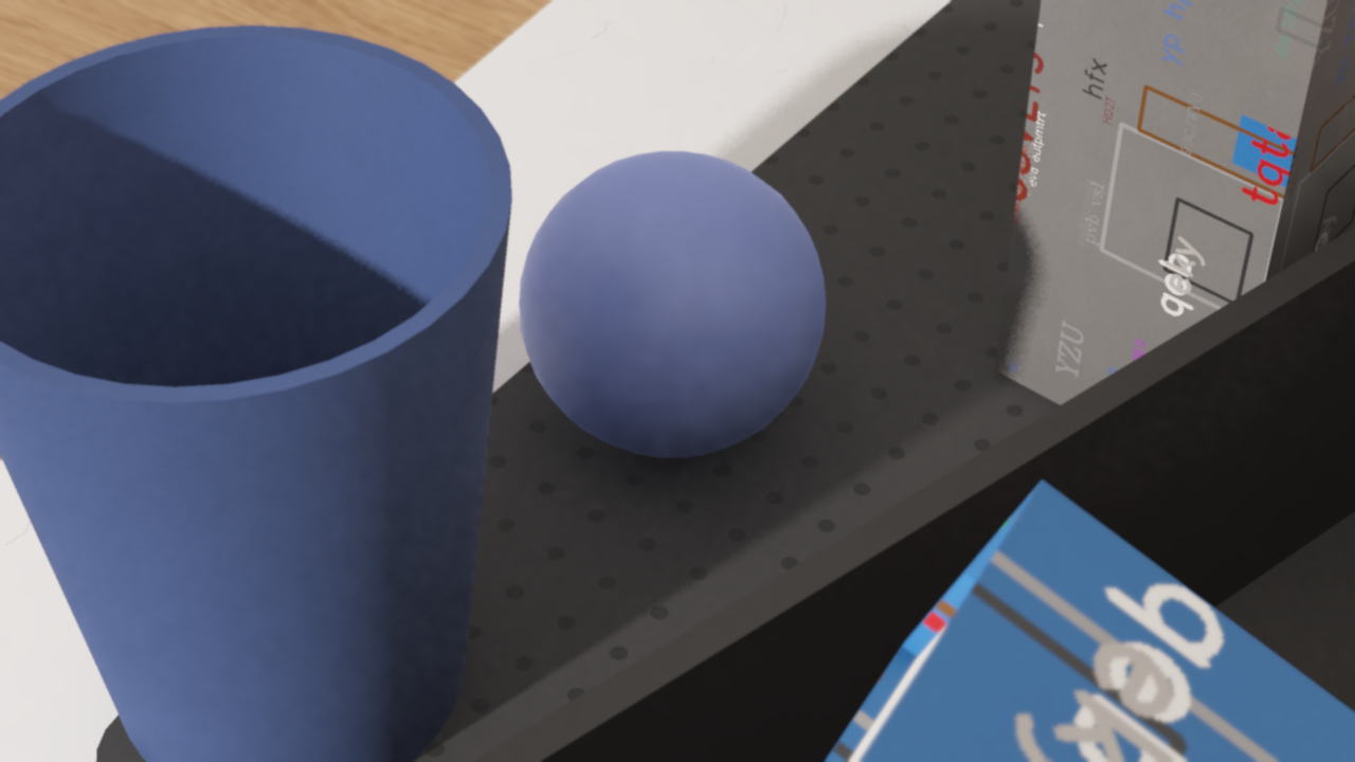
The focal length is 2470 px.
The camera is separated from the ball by 42.9 cm.
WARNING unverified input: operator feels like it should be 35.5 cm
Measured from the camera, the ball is 42.9 cm away.
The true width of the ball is 5.5 cm.
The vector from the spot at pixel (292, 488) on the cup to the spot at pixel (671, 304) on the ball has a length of 10.4 cm.
